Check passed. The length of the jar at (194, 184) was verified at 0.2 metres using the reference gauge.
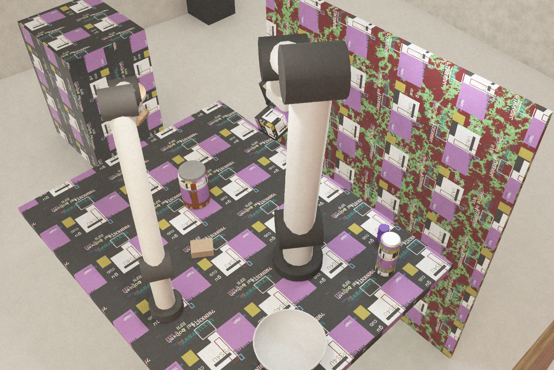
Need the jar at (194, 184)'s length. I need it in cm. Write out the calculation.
Actual size = 20.0 cm (your figure)
Answer: 20.0 cm
